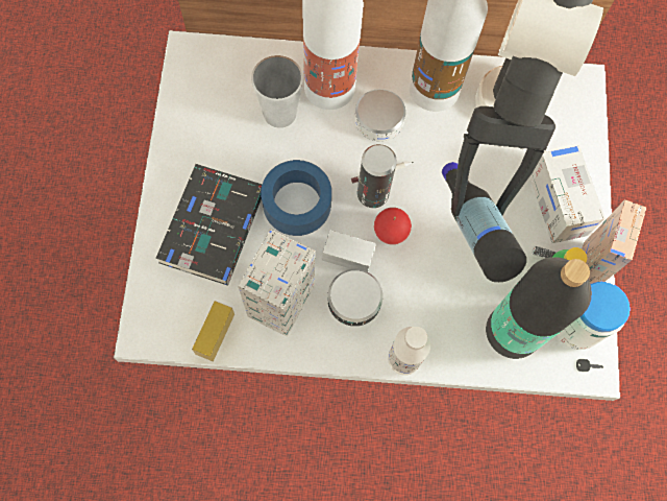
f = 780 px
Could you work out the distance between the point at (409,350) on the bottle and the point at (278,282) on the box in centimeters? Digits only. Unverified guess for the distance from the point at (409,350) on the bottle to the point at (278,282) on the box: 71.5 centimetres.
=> 20.3
